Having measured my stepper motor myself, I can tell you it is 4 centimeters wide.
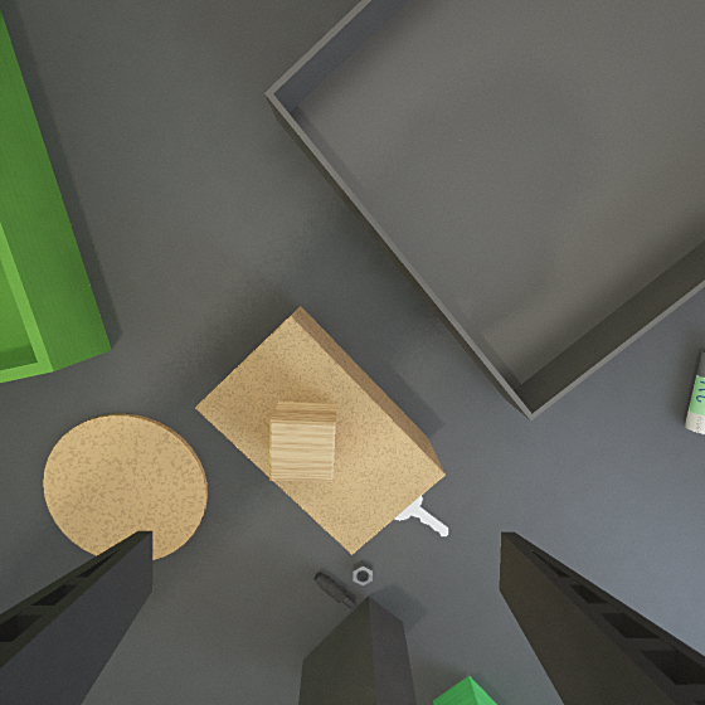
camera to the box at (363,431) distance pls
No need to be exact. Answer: 23 centimeters
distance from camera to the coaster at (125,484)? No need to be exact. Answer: 28 centimeters
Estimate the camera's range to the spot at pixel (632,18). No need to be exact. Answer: 24 centimeters
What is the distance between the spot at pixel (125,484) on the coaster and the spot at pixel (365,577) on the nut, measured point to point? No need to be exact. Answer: 17 centimeters
